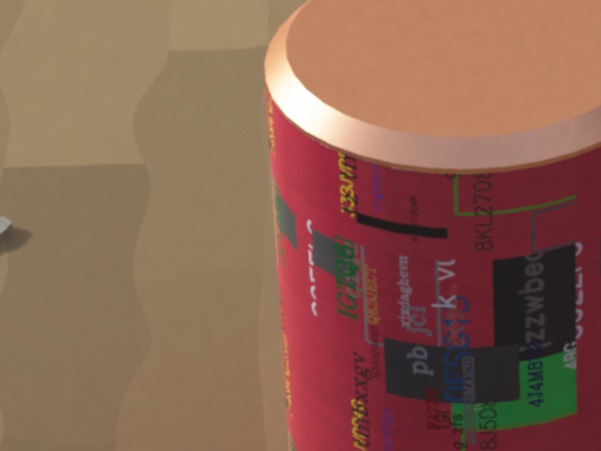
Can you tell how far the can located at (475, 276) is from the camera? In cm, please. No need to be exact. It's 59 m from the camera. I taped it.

Roughly 59 cm. The 59 m figure must have the wrong number or unit.

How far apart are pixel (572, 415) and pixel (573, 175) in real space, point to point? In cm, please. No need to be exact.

About 5 cm.

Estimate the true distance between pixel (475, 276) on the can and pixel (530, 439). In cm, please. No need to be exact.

About 4 cm.

